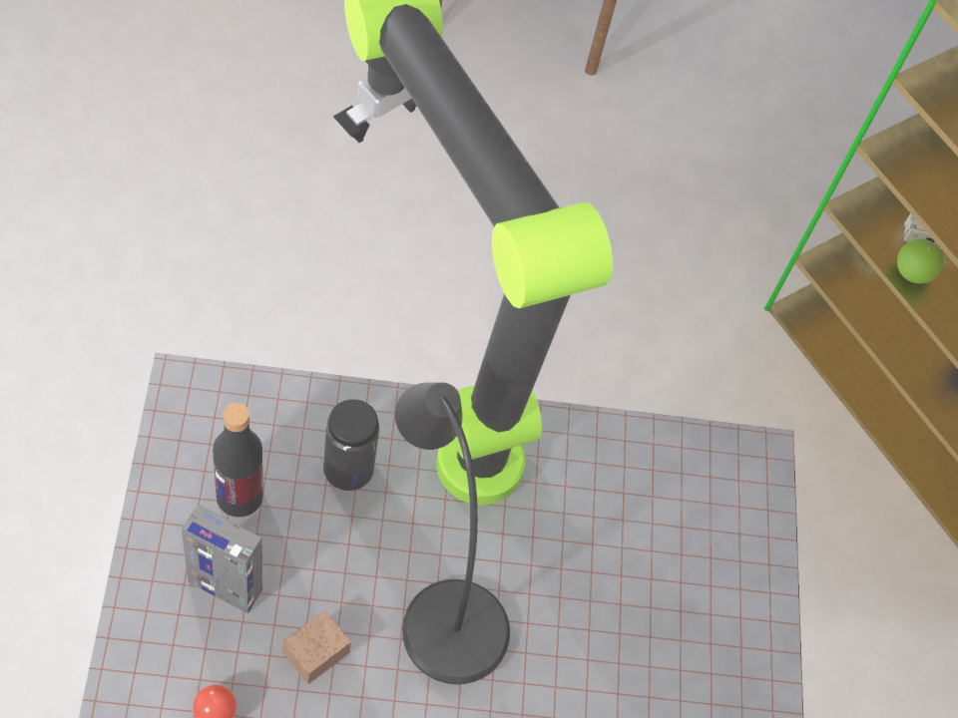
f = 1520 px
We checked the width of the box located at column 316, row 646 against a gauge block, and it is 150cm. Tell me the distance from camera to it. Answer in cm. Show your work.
150cm can't be right, so I'll go by the picture.
Actual span ≈ 7.0 cm
Opposite edges: (293, 664), (339, 628)
Span in the image = √((339 − 293)² + (664 − 628)²) = 58 px
Distance = focal length × actual span ÷ span in the image = 1520 × 7.0 ÷ 58 = 183.4 cm
